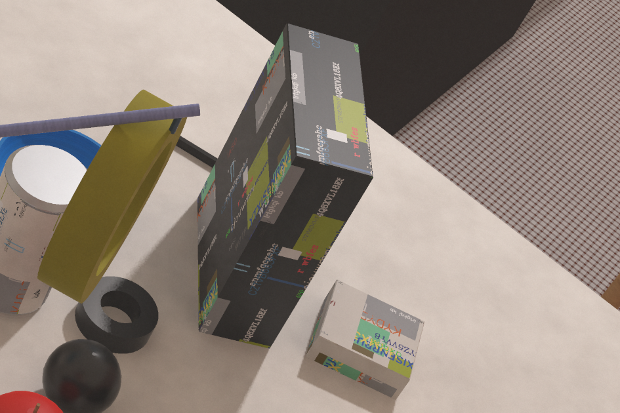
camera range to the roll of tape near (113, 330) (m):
1.3
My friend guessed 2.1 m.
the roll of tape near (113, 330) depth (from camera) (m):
1.3
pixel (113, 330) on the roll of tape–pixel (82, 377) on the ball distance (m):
0.1
